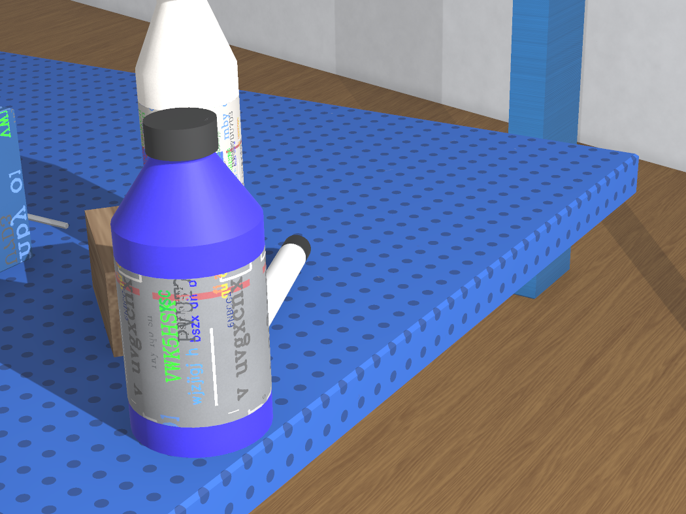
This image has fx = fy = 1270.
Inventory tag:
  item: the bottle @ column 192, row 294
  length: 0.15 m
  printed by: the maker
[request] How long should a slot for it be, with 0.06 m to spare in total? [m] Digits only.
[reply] 0.21
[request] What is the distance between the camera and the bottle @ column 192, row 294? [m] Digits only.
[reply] 0.515
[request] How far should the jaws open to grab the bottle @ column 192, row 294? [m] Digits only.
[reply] 0.063
